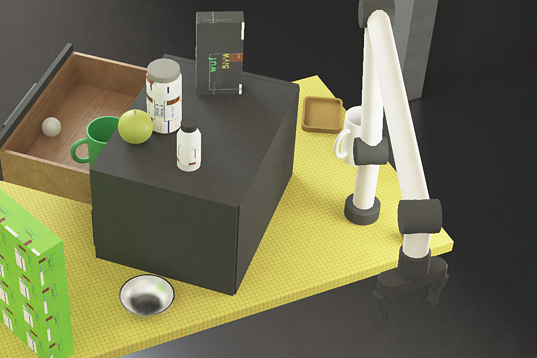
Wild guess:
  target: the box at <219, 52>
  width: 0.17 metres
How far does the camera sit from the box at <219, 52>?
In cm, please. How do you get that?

True size ≈ 9.0 cm
Edge pixels: (196, 52), (242, 53)
Apparent size = √((242 - 196)² + (53 - 52)²) = 46 px
Focal length ≈ 1190 px
Depth = focal length × true size / apparent size = 1190 × 9.0 / 46 = 232.8 cm
